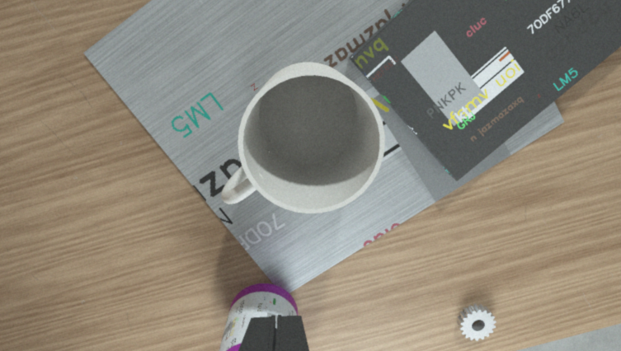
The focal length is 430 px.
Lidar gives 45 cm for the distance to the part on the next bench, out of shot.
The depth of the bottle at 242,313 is 37.4 cm.
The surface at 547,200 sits 39.9 cm from the camera.
